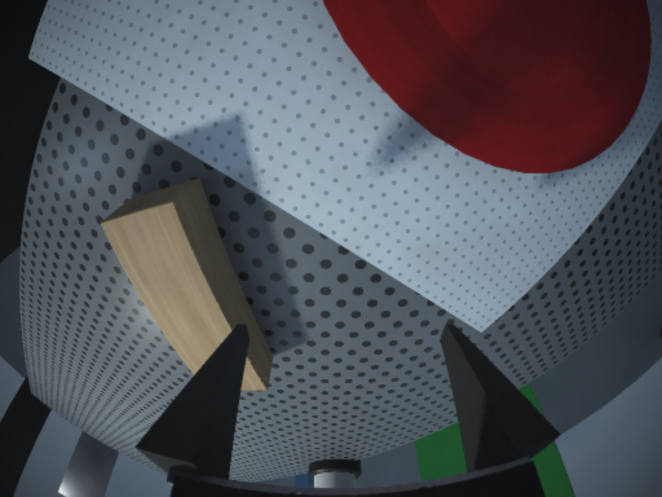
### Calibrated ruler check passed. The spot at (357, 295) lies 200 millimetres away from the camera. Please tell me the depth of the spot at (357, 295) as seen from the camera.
200 millimetres

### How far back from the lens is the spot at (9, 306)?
Around 1222 millimetres

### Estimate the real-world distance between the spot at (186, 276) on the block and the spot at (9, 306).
Around 2585 millimetres

